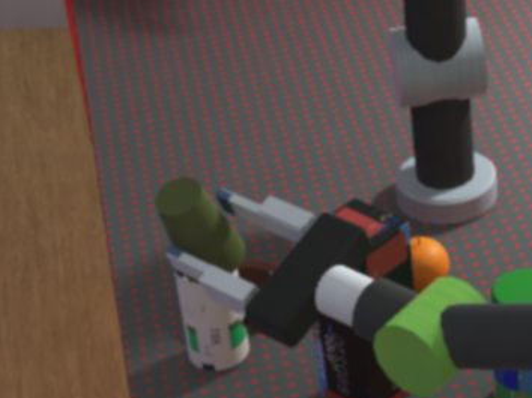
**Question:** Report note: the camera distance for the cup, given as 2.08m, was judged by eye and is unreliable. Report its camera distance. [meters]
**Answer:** 1.7

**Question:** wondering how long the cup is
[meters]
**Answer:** 0.11

